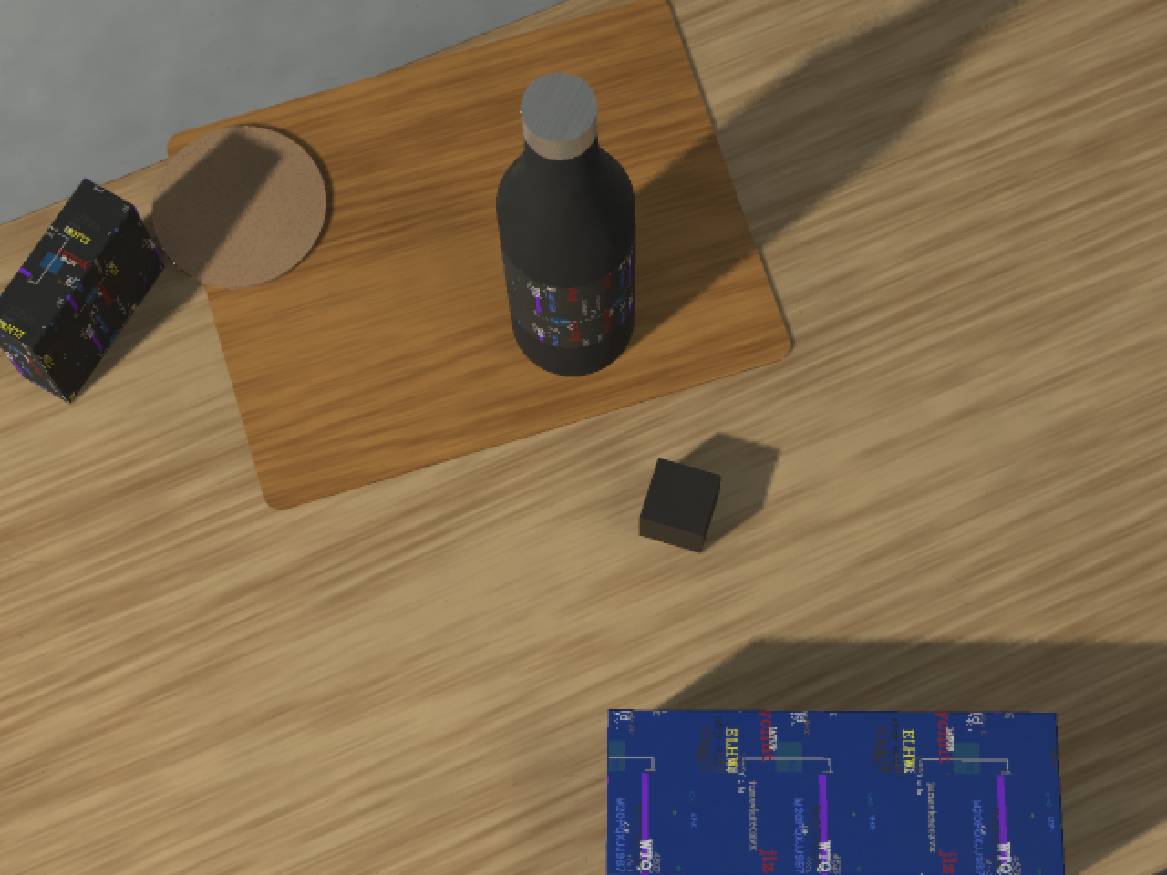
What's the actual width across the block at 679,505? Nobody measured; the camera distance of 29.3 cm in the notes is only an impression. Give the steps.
Distance ≈ 108.1 cm
Endpoints: (647, 496), (712, 515)
Span in pixels = √((712 - 647)² + (515 - 496)²) = 68 px
Focal length ≈ 2340 px
Real span = distance × span in pixels / focal length = 108.1 × 68 / 2340 = 3.1 cm
